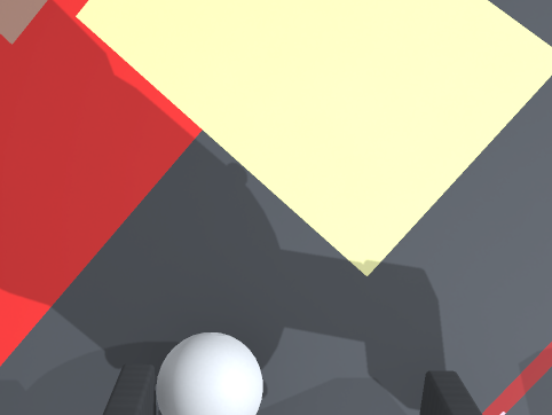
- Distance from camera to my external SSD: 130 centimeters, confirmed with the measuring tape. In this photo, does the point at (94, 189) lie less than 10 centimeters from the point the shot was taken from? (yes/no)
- No
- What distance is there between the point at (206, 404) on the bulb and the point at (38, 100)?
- Approximately 10 centimeters
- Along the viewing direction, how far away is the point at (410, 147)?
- Approximately 14 centimeters
